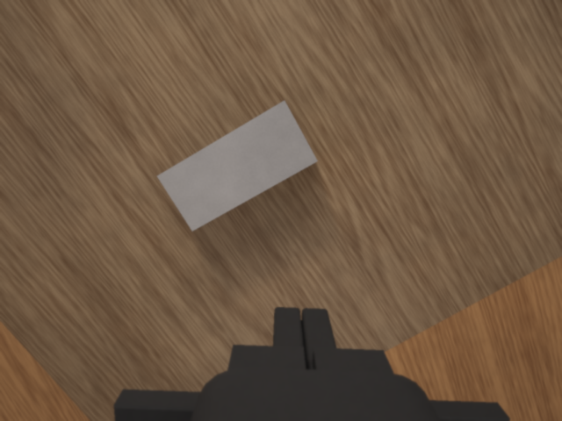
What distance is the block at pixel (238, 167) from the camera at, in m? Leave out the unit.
0.205
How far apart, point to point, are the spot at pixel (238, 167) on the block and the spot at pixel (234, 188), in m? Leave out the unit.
0.012
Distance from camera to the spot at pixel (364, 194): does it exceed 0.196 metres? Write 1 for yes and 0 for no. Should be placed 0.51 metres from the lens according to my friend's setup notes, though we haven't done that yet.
1.
